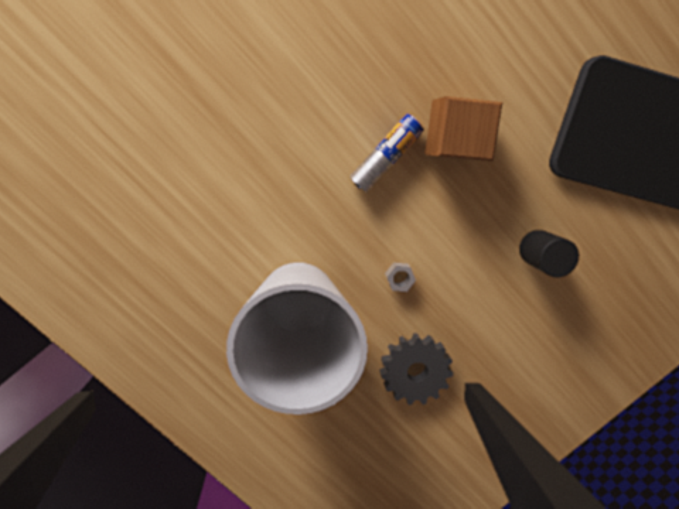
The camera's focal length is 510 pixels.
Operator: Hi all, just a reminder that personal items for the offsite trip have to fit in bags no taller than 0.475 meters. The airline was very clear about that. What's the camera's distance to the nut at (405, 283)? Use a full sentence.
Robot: The distance from the camera to the nut at (405, 283) is 0.323 meters.
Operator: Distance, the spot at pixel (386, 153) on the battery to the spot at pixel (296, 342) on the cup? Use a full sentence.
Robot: Measured point to point, the spot at pixel (386, 153) on the battery and the spot at pixel (296, 342) on the cup are 0.127 meters apart.
